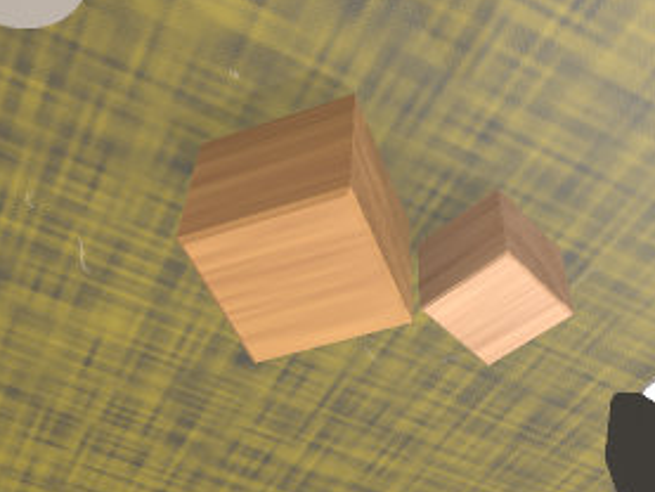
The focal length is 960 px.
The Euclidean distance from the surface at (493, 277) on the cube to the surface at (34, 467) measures 192 mm.
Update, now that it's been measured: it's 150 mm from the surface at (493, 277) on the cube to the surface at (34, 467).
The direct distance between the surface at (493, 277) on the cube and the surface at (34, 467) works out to 150 mm.
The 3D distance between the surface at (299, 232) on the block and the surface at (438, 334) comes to 72 mm.
